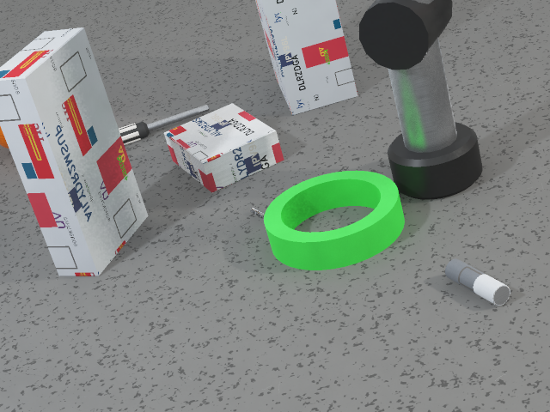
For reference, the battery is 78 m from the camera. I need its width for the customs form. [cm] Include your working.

78 m can't be right, so I'll go by the picture.
Distance from the camera ≈ 77.8 cm
Opposite edges: (472, 291), (482, 272)
Size in the image = √((482 − 472)² + (291 − 272)²) = 21 px
Focal length ≈ 1200 px
Physical size = distance from the camera × size in the image / focal length = 77.8 × 21 / 1200 = 1.4 cm
